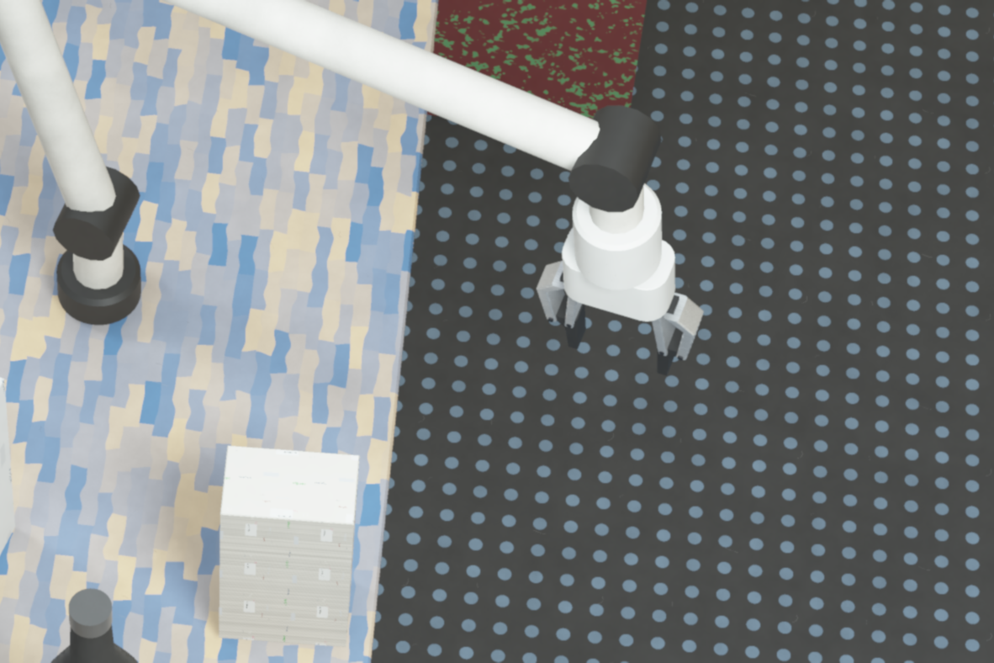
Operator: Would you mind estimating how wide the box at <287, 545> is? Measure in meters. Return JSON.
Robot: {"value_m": 0.1}
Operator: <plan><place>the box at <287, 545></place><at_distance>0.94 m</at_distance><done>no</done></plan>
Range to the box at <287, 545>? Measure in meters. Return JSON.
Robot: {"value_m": 2.88}
